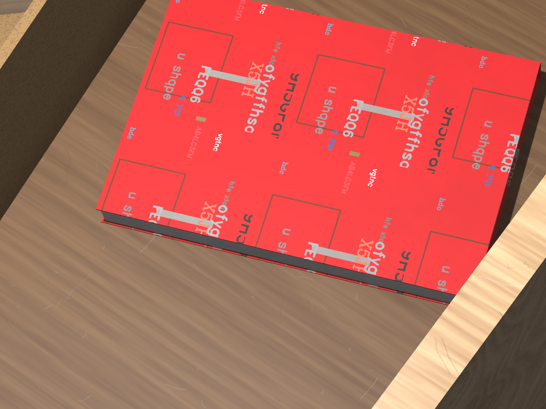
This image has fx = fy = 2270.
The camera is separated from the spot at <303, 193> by 4.5 ft.
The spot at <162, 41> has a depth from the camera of 4.6 ft.
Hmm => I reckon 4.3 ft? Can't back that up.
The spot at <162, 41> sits 4.6 ft from the camera.
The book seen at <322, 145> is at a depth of 4.5 ft.
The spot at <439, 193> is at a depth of 4.4 ft.
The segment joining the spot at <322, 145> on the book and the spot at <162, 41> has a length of 0.4 ft.
